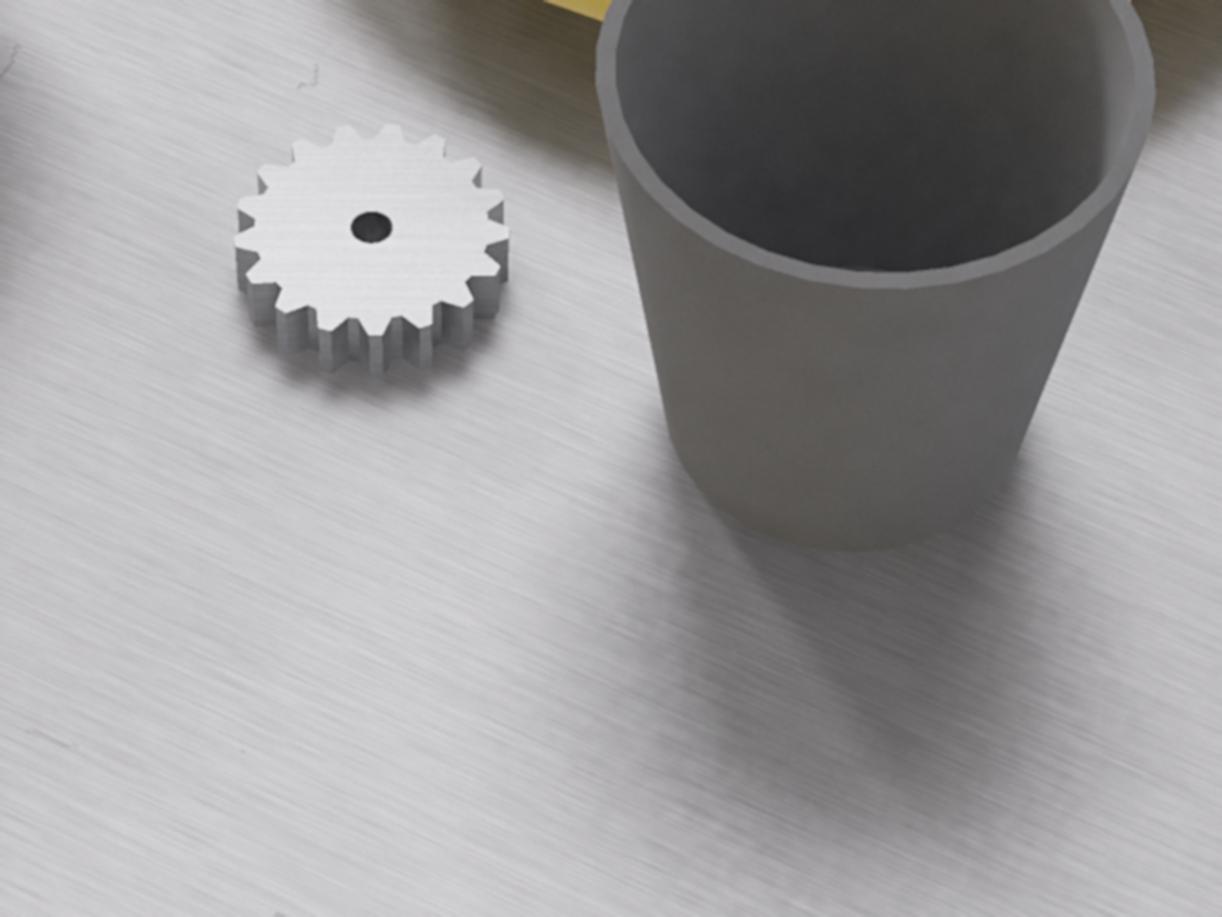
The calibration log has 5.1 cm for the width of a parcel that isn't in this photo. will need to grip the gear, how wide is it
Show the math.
Depth ≈ 84.8 cm
Edges: (236, 256), (508, 246)
Size in pixels = √((508 - 236)² + (256 - 246)²) = 272 px
Focal length ≈ 5040 px
Physical size = depth · size in pixels / focal length = 84.8 · 272 / 5040 = 4.6 cm
